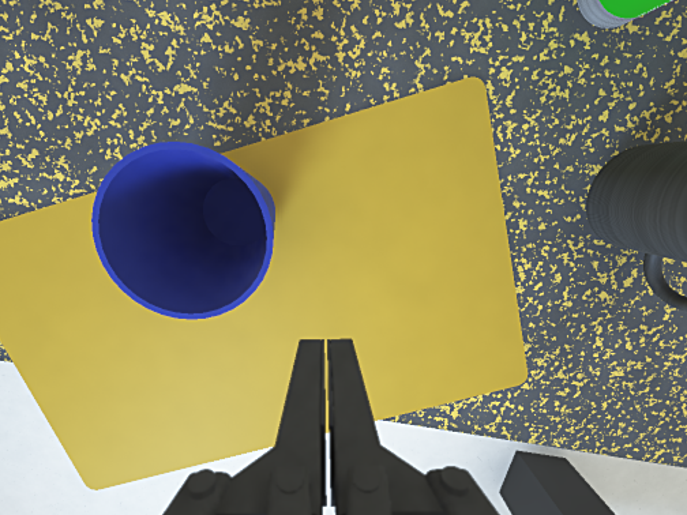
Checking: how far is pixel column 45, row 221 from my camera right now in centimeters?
23.5 centimetres
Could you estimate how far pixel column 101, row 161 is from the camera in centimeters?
23.1 centimetres
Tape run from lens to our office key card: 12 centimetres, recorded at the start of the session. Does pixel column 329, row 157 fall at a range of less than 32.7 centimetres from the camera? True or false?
True
